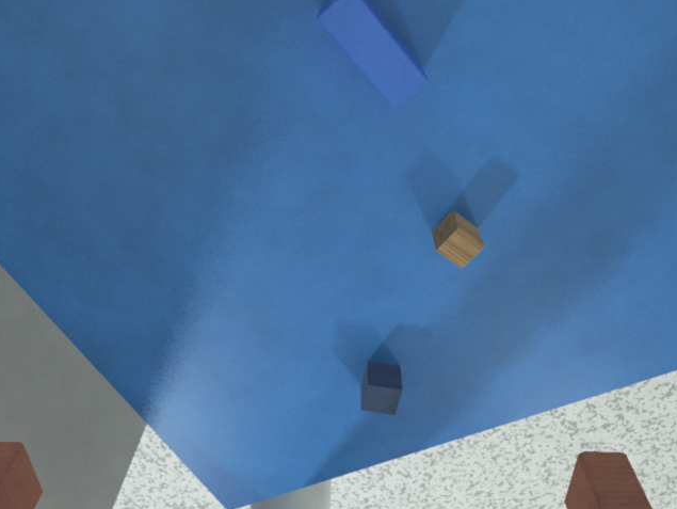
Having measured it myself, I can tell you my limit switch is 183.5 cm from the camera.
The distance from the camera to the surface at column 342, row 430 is 52.9 cm.
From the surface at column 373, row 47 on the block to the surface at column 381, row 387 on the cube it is 26 cm.
